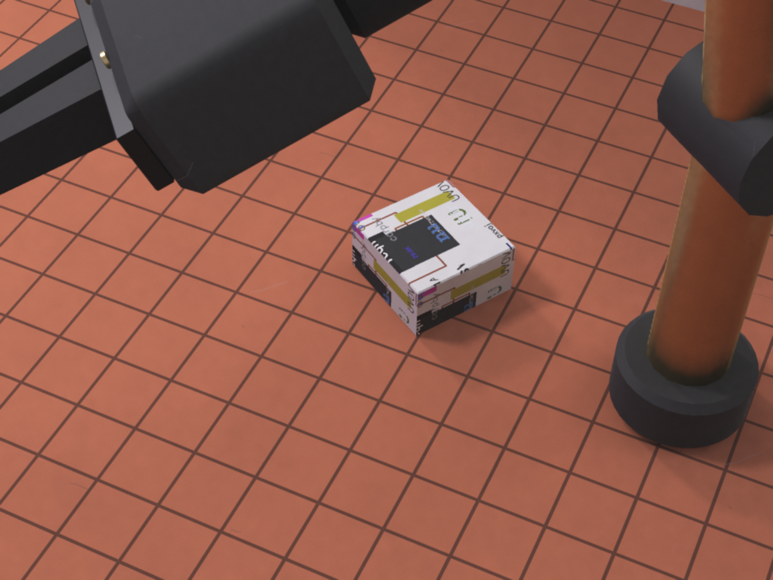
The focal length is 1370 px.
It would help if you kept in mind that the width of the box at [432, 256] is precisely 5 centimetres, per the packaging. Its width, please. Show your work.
Physical size ≈ 5.0 cm (from the question)
Answer: 5.0 cm
